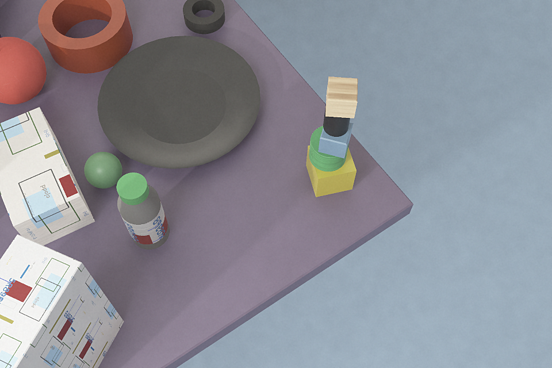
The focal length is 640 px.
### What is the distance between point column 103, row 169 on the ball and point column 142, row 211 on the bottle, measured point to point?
10.7 cm.

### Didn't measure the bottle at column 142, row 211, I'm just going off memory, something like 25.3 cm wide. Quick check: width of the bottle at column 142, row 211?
4.1 cm.

